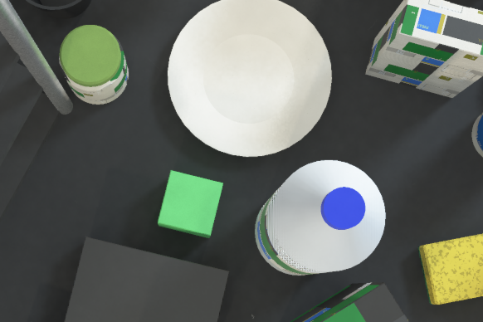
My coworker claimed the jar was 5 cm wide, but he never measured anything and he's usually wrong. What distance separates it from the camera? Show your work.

Physical size ~ 5.9 cm
Edges: (63, 74), (124, 54)
Size in the image = sqrt((124 - 63)**2 + (74 - 54)**2) = 64 px
Focal length ~ 1040 px
Distance from the camera = focal length * physical size / size in the image = 1040 * 5.9 / 64 = 95.9 cm
